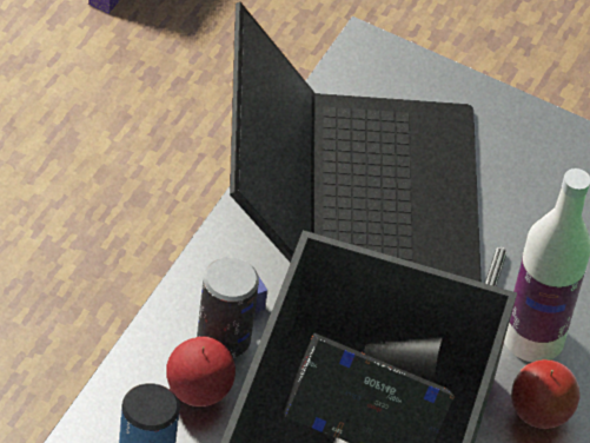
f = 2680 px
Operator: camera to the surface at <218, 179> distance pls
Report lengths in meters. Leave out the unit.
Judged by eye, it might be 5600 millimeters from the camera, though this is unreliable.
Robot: 4.27
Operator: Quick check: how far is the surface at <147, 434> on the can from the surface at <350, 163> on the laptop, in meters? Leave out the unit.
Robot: 0.57
